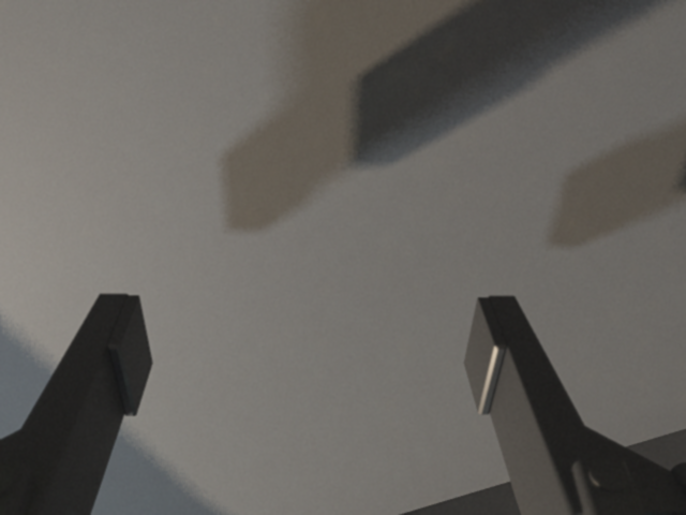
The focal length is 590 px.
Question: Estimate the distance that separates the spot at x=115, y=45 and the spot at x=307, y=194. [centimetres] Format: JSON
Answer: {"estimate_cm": 4.6}

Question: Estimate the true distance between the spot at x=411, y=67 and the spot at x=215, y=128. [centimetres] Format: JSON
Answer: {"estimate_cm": 4}

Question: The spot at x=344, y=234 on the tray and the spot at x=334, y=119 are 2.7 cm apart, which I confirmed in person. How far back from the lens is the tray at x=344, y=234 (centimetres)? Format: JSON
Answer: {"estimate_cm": 13.3}

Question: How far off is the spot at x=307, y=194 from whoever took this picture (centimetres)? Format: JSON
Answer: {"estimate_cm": 12.7}

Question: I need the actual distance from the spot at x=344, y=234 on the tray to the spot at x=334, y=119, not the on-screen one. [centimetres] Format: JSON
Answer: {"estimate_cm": 2.7}

